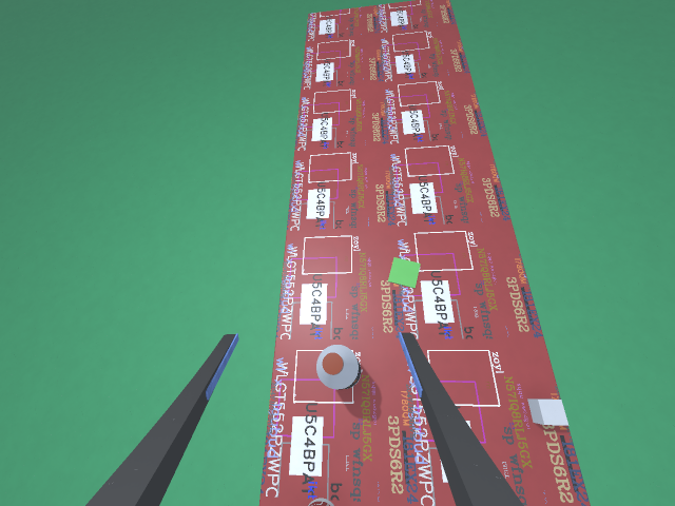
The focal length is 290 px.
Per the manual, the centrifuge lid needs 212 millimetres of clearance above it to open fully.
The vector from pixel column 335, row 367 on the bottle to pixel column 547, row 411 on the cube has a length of 380 millimetres.
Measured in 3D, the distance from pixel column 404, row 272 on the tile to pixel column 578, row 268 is 1267 millimetres.
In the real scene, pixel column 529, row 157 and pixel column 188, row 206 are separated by 2103 millimetres, point to point.
